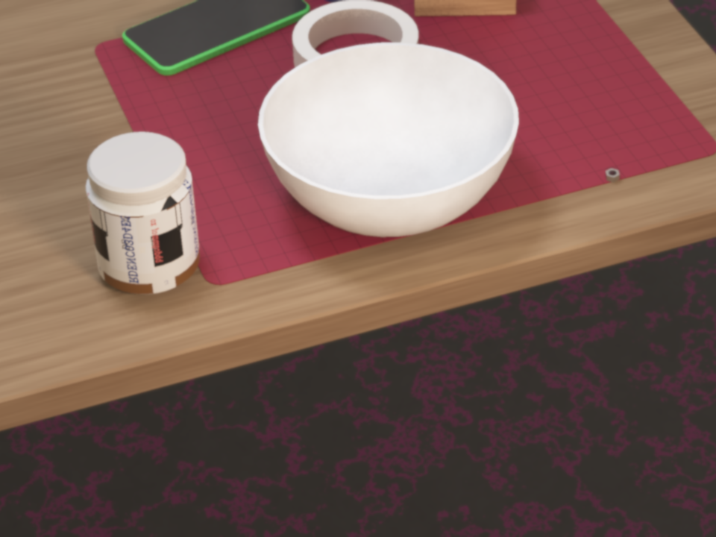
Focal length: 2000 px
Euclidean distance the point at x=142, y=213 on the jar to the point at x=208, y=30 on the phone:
33 centimetres
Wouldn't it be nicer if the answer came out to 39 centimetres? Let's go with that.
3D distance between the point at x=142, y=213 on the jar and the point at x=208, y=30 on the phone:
33 centimetres
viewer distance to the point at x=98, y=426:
242 centimetres
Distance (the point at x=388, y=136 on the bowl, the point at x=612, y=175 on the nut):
17 centimetres
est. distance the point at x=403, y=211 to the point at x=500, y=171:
8 centimetres
